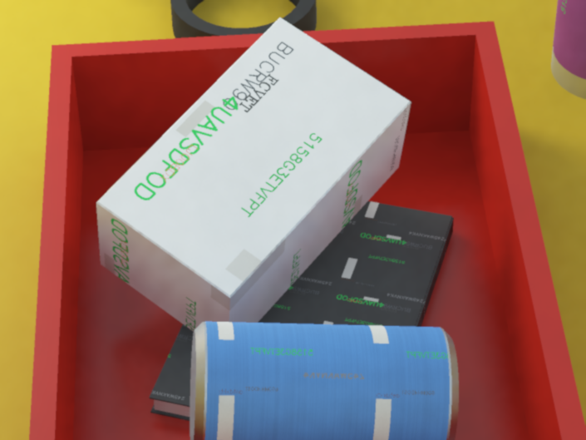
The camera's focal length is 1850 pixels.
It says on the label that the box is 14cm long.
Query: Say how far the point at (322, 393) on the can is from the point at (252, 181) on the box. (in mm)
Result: approximately 131mm
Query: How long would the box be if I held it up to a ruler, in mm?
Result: 140mm
